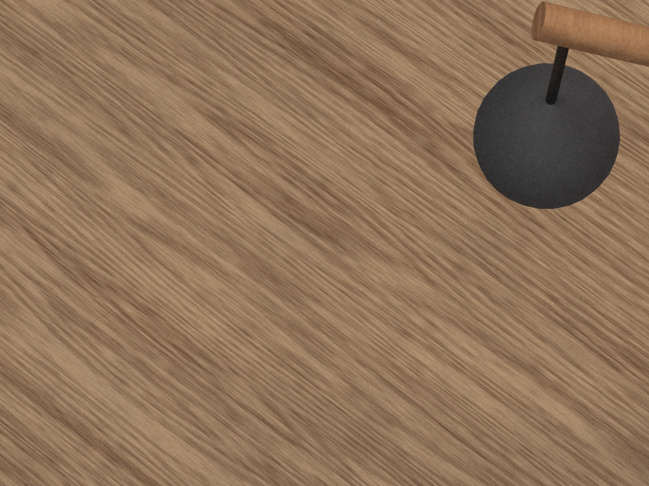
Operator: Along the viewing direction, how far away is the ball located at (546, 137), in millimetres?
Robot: 550mm
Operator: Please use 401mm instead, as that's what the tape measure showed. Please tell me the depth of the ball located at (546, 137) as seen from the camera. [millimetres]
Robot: 401mm
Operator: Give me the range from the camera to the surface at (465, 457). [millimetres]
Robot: 582mm
